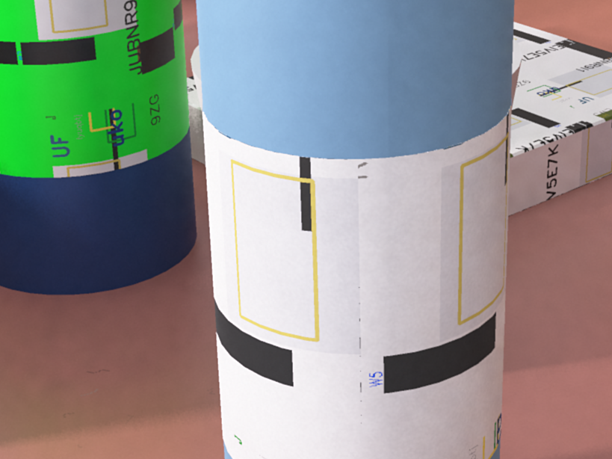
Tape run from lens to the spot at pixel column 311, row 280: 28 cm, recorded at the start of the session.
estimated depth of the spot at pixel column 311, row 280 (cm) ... 28
